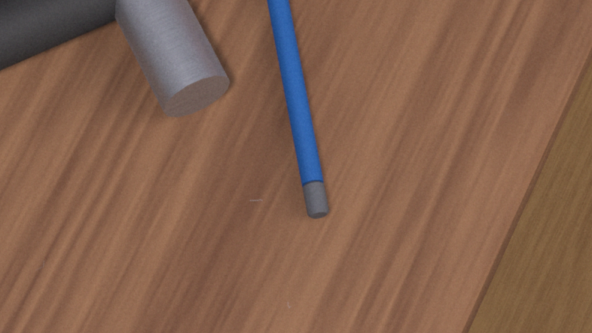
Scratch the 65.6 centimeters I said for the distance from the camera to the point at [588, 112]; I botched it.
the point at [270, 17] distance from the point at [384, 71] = 4.7 centimeters.
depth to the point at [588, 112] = 198.7 centimeters.
